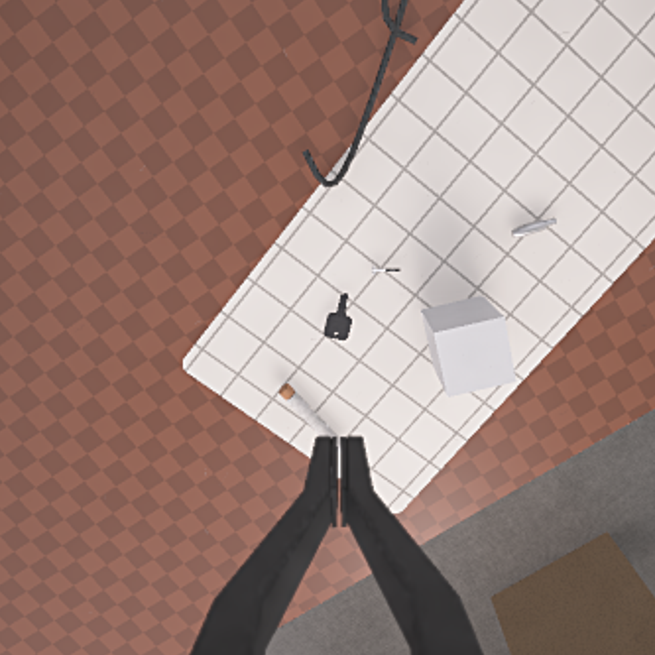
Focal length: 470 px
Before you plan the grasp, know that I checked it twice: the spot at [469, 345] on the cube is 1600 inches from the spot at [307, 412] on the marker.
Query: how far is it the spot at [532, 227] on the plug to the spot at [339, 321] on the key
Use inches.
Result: 7.2 inches or so.
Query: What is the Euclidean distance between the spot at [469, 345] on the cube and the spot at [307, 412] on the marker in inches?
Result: It looks closer to 6.2 inches, so I'd double-check that 1600 inches.
